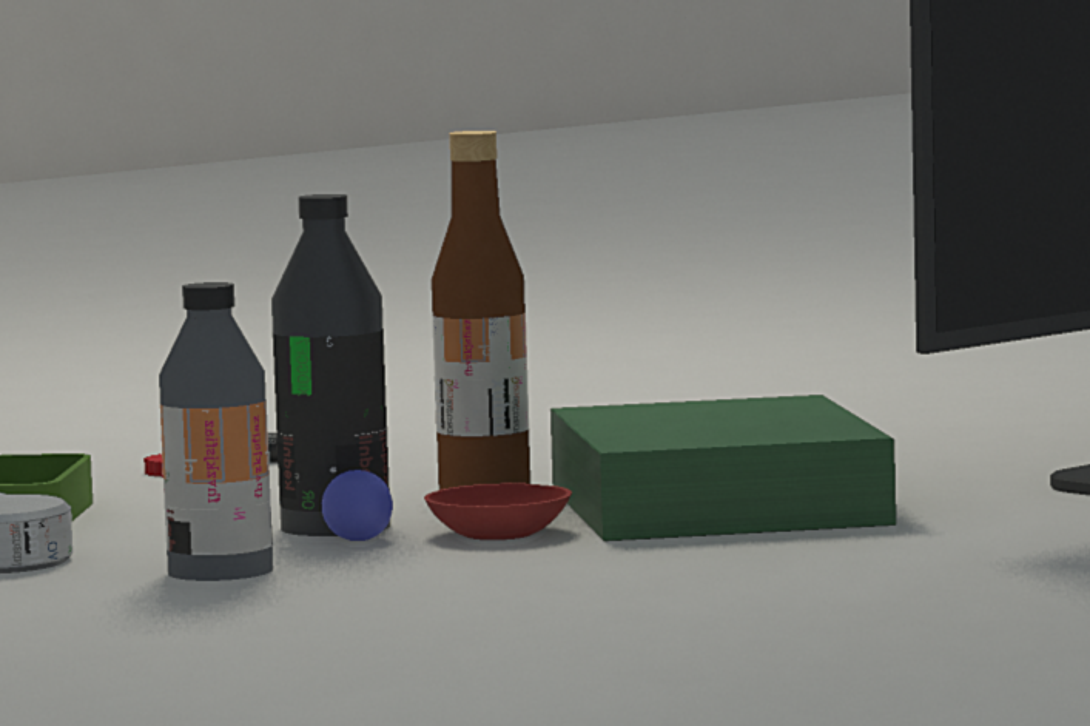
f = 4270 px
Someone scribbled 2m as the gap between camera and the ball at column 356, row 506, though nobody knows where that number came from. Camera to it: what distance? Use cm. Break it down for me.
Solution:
Actual span ~ 4.1 cm
Opposite edges: (322, 505), (392, 505)
Apparent span = 392 - 322 = 70 px
Distance from the camera = focal length * actual span / apparent span = 4270 * 4.1 / 70 = 250.1 cm
